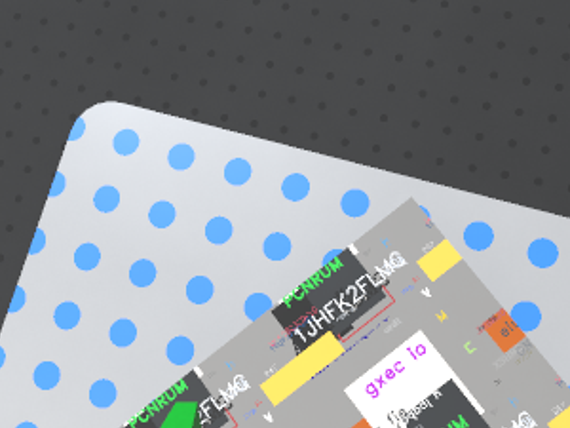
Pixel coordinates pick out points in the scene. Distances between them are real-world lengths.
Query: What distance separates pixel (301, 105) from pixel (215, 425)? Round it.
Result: About 4 in.
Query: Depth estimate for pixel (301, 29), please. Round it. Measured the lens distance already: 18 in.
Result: 18 in.
